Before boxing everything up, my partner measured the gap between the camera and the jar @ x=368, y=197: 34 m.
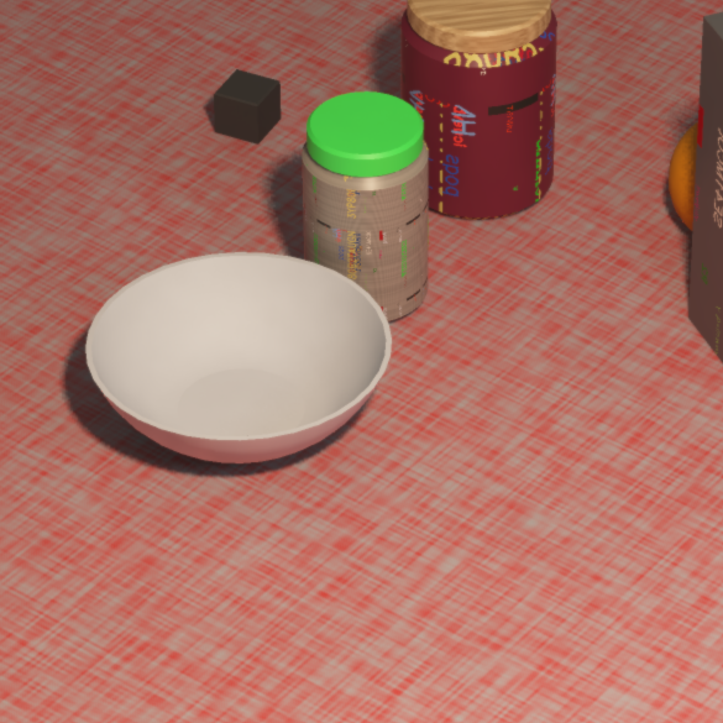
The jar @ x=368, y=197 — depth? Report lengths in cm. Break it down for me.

34 m can't be right, so I'll go by the picture.
Actual size ≈ 6.7 cm
Opposite edges: (303, 207), (428, 207)
Size in the image = 428 − 303 = 125 px
Focal length ≈ 4120 px
Depth = focal length × actual size / size in the image = 4120 × 6.7 / 125 = 220.8 cm
